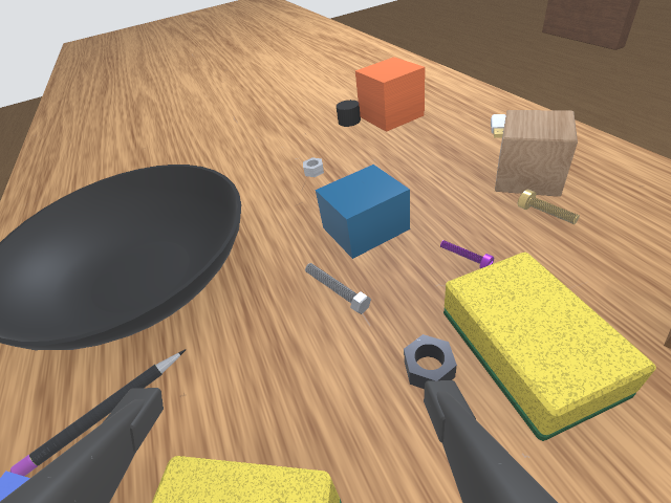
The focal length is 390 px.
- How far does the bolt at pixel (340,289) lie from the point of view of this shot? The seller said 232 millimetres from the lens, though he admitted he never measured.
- 267 millimetres
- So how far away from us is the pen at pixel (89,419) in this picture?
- 224 millimetres
